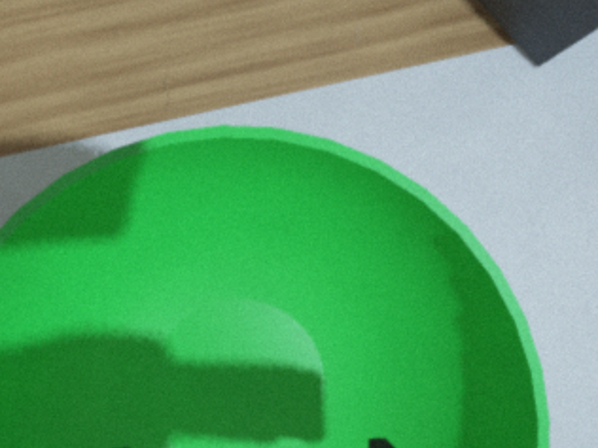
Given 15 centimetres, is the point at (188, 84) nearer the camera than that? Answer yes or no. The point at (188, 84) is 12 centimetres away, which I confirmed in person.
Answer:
Yes.
